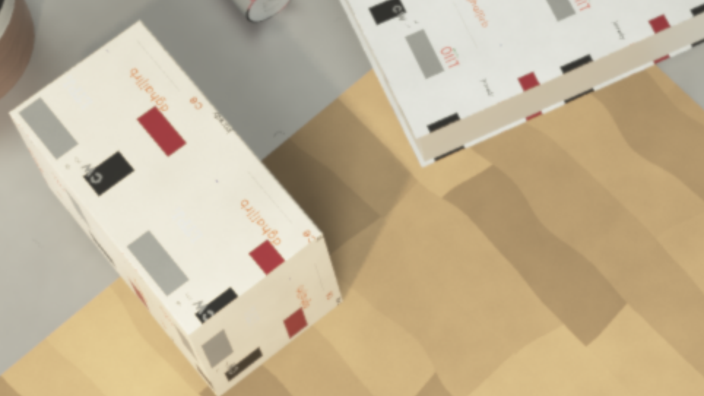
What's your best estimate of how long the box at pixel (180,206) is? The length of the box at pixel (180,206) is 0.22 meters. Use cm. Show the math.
Physical size ≈ 22.0 cm (your figure)
So the length is 22.0 cm.
